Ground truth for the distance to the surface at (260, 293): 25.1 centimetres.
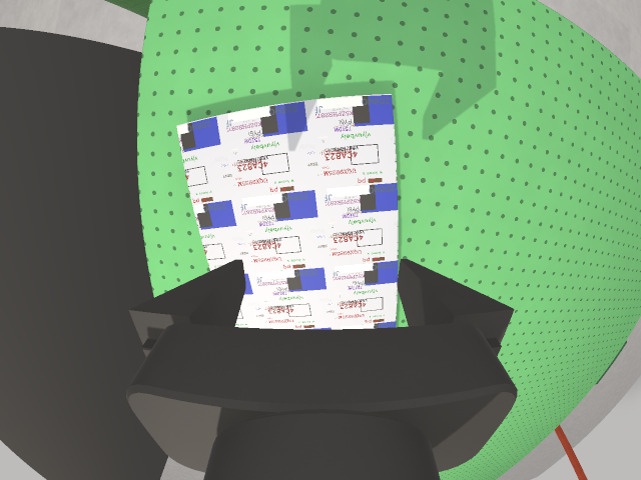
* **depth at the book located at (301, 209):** 21.9 centimetres
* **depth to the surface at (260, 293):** 25.1 centimetres
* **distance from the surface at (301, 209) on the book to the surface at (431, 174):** 10.9 centimetres
